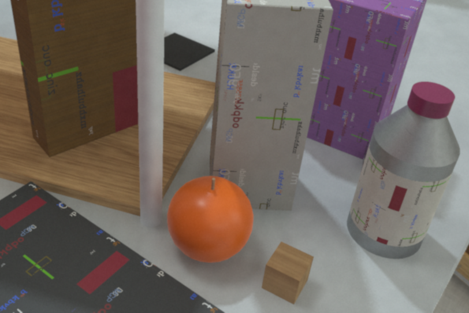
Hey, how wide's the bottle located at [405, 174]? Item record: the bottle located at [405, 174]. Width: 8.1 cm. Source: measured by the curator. 8.1 cm.
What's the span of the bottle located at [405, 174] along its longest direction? 19.6 cm.
